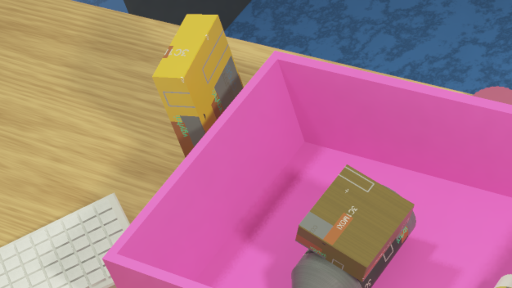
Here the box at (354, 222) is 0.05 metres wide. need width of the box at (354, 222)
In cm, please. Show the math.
Real span = 5.0 cm (your figure)
No estimate is needed, so the answer is 5.0 cm.
